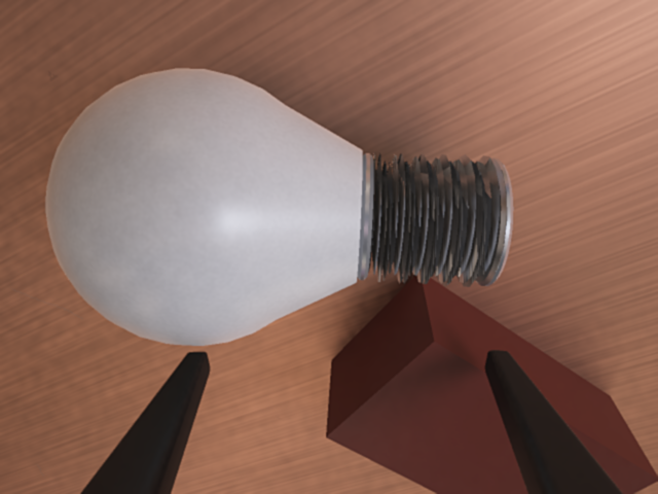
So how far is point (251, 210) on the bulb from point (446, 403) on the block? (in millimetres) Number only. 74
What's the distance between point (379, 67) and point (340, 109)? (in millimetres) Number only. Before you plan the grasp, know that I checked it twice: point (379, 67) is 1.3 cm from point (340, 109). 13
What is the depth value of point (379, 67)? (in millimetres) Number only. 105
